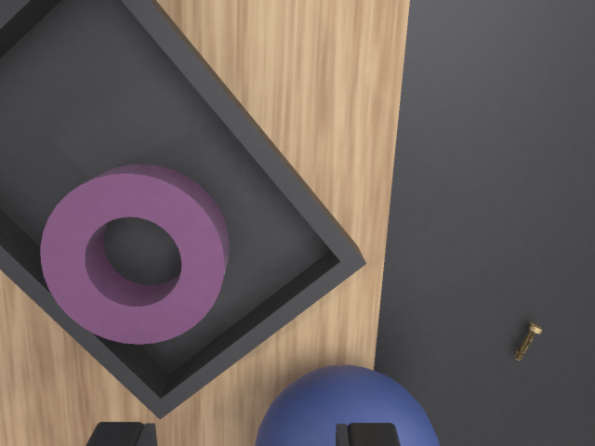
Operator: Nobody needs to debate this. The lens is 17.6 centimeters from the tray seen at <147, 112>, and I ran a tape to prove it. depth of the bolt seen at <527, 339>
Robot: Approx. 20.6 centimeters
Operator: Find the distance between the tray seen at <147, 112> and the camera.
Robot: 17.6 centimeters
